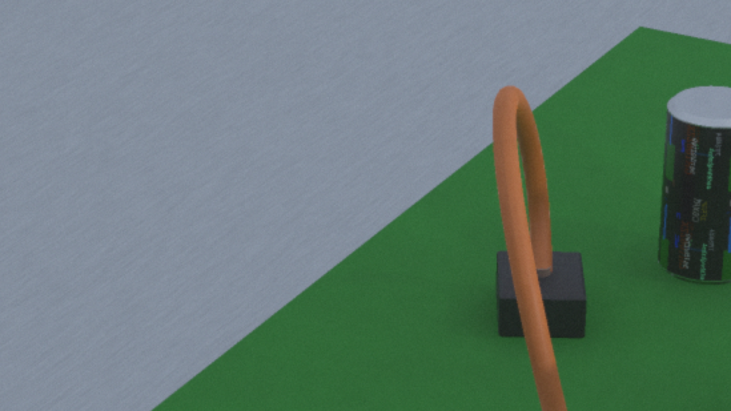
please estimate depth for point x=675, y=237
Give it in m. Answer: 1.95 m
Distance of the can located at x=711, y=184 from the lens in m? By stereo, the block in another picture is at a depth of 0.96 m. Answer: 1.92 m
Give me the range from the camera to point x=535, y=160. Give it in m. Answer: 1.87 m
